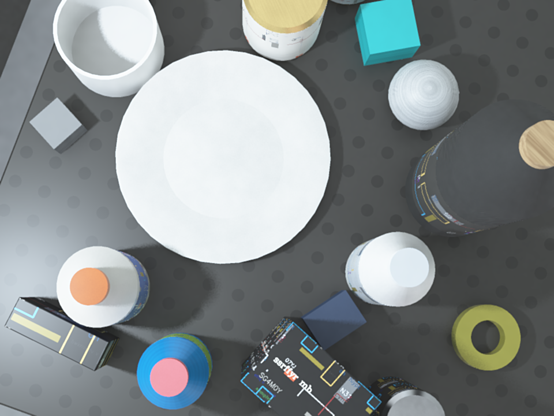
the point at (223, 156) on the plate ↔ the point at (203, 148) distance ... 0.8 inches
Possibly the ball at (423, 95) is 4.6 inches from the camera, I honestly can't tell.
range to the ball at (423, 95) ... 35.4 inches
